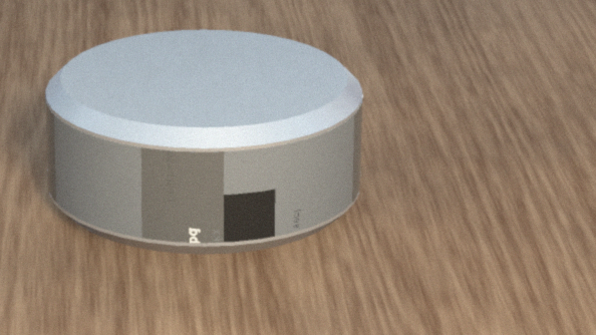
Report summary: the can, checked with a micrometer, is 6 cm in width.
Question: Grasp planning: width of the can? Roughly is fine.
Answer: 6 cm

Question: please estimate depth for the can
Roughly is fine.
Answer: About 43 cm

